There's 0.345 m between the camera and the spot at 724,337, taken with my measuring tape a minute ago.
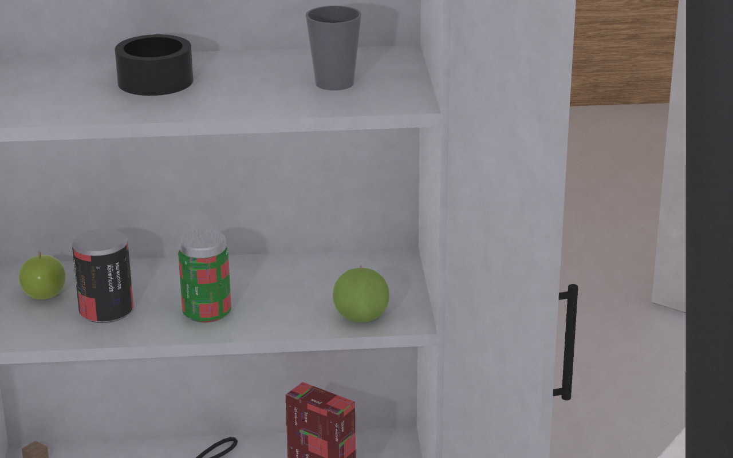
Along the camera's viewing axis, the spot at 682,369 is 2.226 m out.
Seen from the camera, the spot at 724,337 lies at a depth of 0.345 m.
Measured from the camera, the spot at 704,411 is 0.358 m away.
